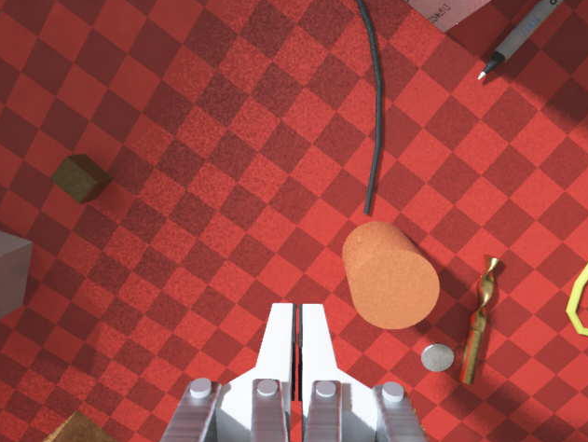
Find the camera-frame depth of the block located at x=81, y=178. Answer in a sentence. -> The depth at the block located at x=81, y=178 is 194 mm.
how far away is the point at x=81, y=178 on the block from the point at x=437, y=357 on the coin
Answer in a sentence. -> From the point at x=437, y=357 on the coin to the point at x=81, y=178 on the block it is 240 mm.
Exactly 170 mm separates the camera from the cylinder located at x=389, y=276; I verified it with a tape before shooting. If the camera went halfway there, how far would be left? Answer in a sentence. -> That comes to 85 mm.
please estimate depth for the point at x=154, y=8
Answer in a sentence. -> Relative to the camera, the point at x=154, y=8 sits at a depth of 191 mm.
